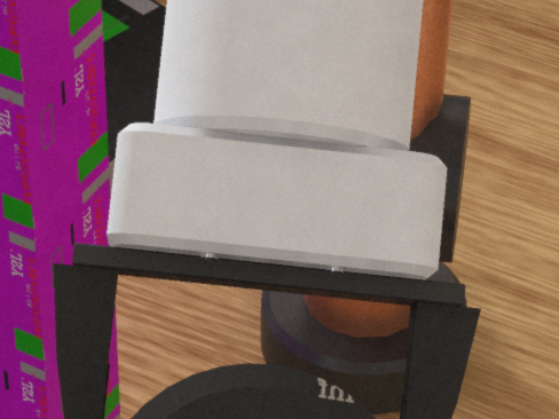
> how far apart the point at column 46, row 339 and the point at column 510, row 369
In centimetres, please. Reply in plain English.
The straight-line distance between the point at column 46, row 339 and the point at column 510, row 369 is 25.2 cm.
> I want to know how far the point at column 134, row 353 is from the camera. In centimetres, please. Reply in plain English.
The depth of the point at column 134, row 353 is 102.1 cm.
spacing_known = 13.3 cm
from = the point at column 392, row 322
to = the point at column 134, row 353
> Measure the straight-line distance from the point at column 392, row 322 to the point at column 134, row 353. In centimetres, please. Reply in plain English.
The direct distance between the point at column 392, row 322 and the point at column 134, row 353 works out to 13.3 cm.
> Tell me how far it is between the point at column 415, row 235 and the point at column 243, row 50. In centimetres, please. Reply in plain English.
The direct distance between the point at column 415, row 235 and the point at column 243, row 50 works out to 6.7 cm.
